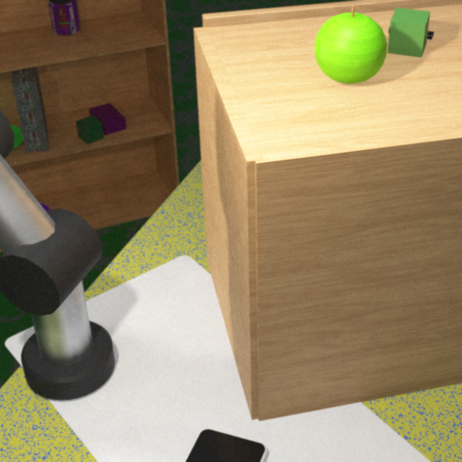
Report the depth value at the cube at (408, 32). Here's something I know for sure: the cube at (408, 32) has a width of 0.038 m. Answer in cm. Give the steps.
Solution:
Actual span = 3.8 cm, as given
Edges: (390, 30), (427, 34)
Span in pixels = √((427 − 390)² + (34 − 30)²) = 37 px
Focal length ≈ 840 px
Distance from the camera = focal length × actual span / span in pixels = 840 × 3.8 / 37 = 86.3 cm
